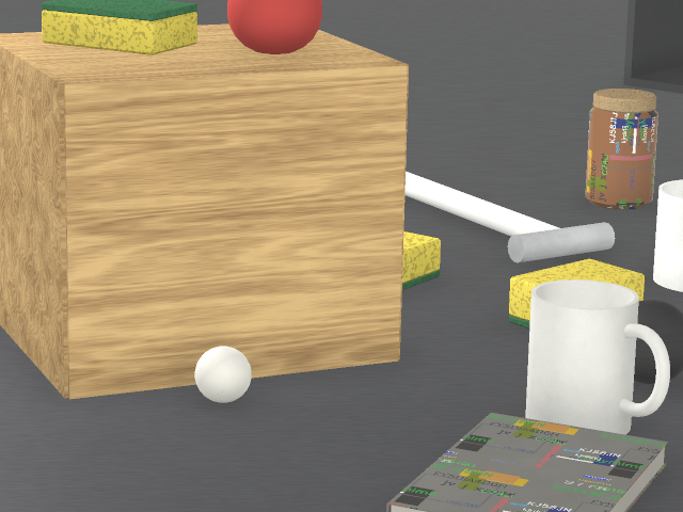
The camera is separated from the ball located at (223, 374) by 1.51 metres.
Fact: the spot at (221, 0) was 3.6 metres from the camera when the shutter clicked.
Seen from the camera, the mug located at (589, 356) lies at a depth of 1.45 metres.
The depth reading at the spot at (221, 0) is 3.6 metres.
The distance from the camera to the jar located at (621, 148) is 2.13 metres.
